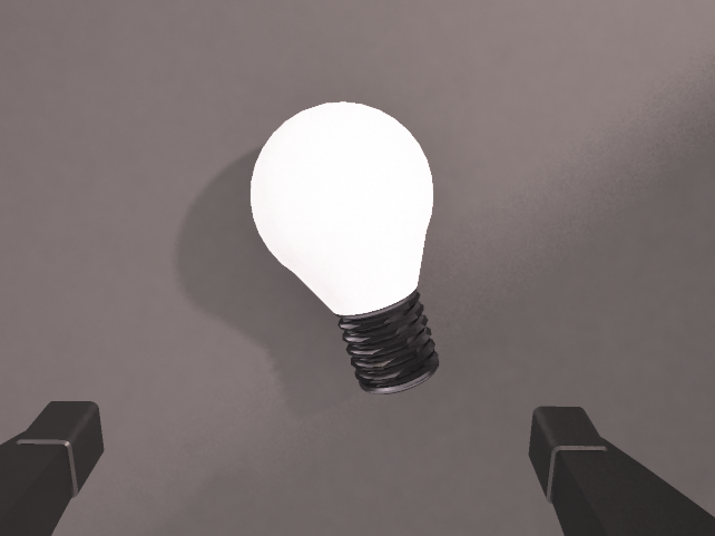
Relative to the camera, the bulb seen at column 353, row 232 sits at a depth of 0.172 metres.
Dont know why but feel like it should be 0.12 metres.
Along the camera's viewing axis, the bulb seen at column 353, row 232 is 0.172 metres out.
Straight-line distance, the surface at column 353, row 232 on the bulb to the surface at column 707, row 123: 0.12 metres.
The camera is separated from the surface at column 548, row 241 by 0.223 metres.
